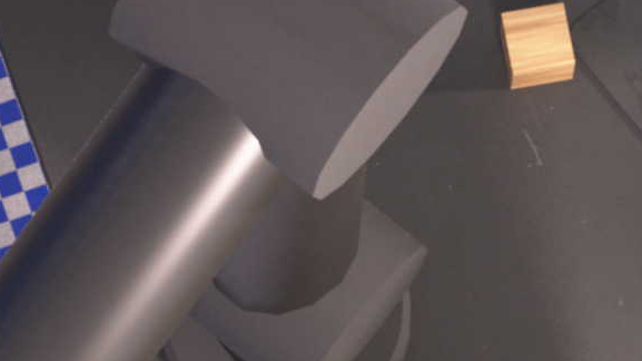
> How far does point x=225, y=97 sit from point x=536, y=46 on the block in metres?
0.56
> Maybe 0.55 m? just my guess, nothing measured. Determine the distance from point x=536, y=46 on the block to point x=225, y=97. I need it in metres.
0.56
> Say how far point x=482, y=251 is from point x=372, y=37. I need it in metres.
0.58
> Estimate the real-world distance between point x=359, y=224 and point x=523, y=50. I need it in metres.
0.28
